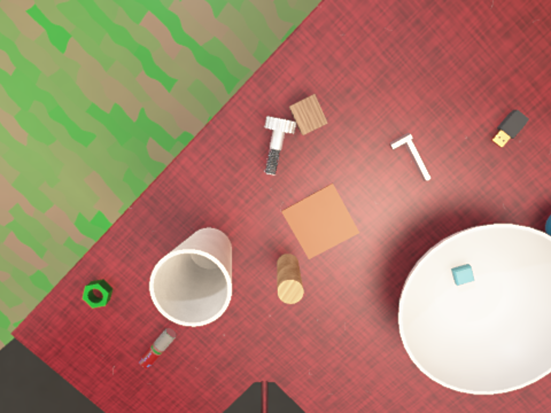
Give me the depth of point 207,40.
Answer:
1.1 m
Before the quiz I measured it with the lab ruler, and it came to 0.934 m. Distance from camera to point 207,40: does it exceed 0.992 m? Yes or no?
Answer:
no
